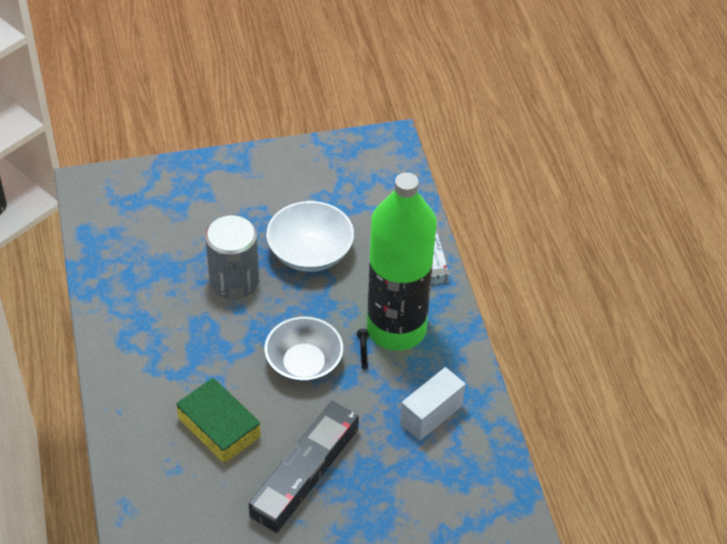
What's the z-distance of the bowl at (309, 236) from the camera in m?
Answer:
The camera is 2.2 metres from the bowl at (309, 236).
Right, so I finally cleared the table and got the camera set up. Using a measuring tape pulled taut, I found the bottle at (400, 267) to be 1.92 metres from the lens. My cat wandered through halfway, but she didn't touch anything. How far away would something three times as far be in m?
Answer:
That comes to 5.76 metres.
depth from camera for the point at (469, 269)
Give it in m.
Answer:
It's 3.12 metres away.
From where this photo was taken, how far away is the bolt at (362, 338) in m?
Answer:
It's 2.06 metres away.
